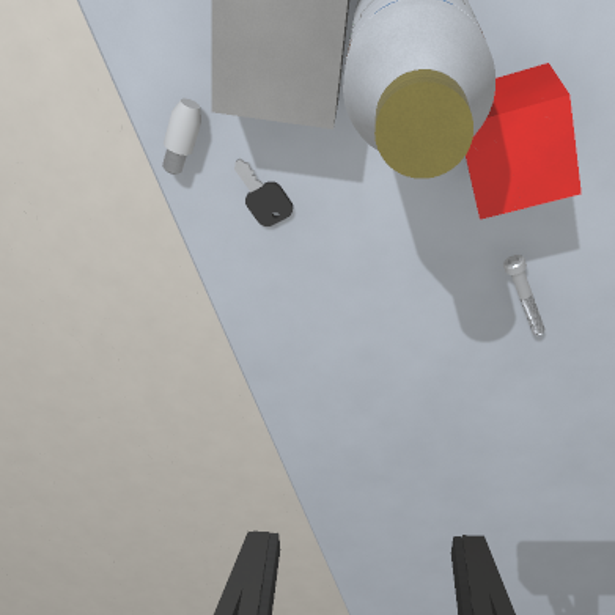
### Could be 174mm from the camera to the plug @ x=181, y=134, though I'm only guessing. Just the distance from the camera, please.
344mm

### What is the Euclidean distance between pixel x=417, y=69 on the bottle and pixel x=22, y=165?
1189mm

